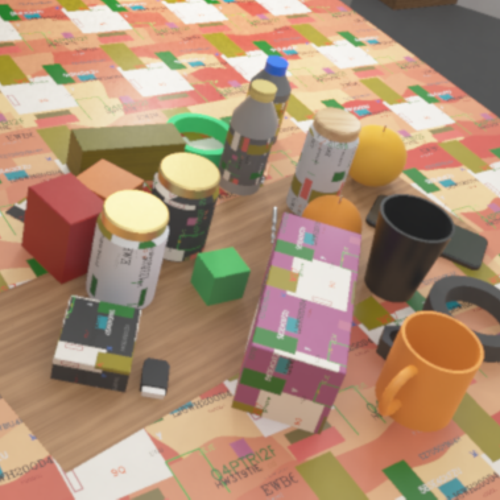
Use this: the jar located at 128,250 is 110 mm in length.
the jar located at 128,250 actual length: 110 mm
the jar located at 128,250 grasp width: 65 mm
